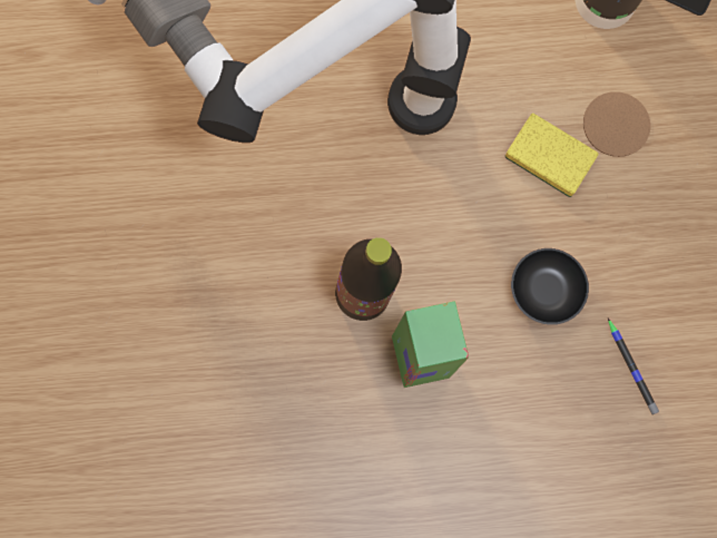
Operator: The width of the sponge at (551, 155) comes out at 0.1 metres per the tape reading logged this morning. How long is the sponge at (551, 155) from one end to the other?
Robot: 0.14 metres.
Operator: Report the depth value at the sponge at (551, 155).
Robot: That's 3.02 metres.
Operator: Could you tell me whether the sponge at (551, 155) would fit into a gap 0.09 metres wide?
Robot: no
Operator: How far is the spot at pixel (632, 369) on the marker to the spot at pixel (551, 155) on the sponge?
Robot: I get 0.41 metres.
